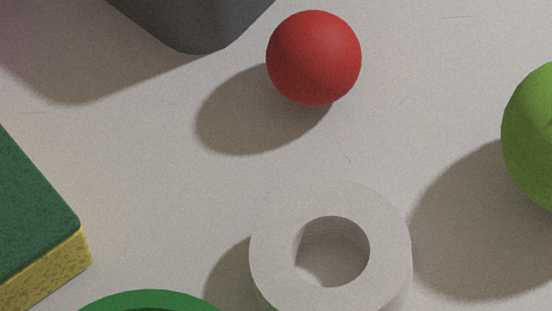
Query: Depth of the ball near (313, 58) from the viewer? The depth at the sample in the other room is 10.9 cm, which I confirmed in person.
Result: 97.9 cm.
